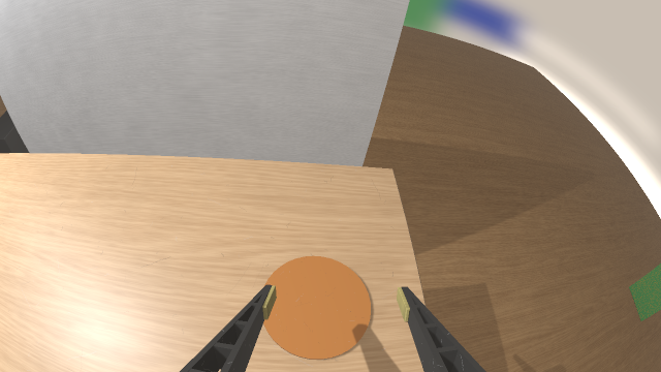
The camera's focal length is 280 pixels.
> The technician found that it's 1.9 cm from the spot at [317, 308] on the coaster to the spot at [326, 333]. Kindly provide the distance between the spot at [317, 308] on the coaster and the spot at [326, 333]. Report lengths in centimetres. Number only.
1.9
